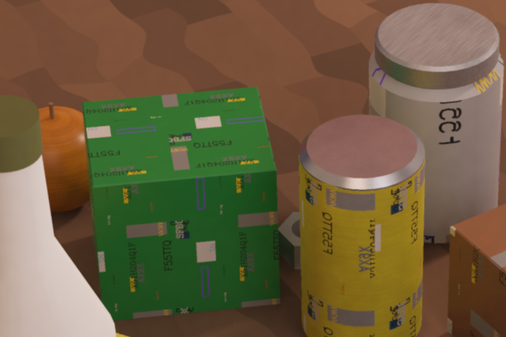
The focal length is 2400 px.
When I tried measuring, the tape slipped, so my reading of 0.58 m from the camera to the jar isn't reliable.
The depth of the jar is 1.32 m.
